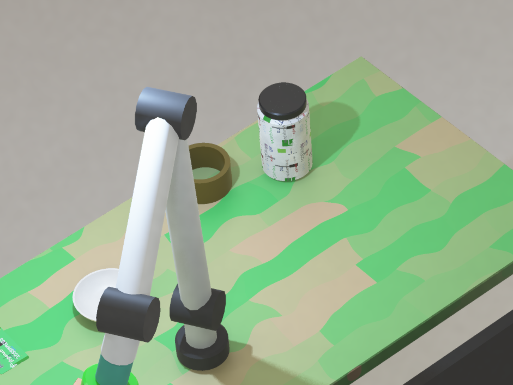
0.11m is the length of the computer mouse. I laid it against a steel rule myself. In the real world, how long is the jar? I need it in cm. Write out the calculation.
Distance ≈ 424.9 cm
Edges: (281, 82), (287, 181)
Size in the image = sqrt((287 - 281)^2 + (181 - 82)^2) = 99 px
Focal length ≈ 2630 px
Actual size = distance * size in the image / focal length = 424.9 * 99 / 2630 = 16.0 cm
